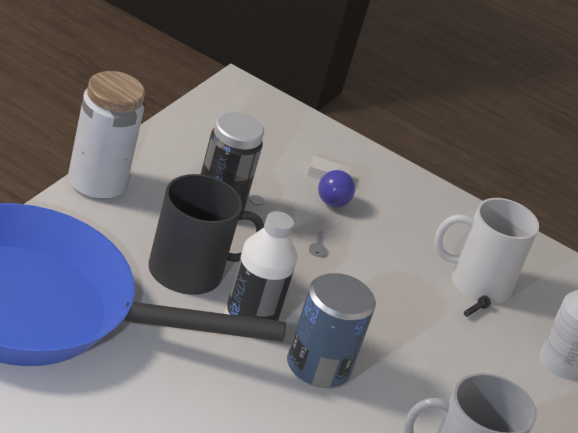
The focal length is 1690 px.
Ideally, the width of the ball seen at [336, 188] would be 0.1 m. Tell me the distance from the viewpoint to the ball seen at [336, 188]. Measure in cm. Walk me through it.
Physical size ~ 4.6 cm
Edge pixels: (318, 188), (355, 188)
Size in the image = 355 - 318 = 37 px
Distance = focal length * physical size / size in the image = 1690 * 4.6 / 37 = 210.1 cm
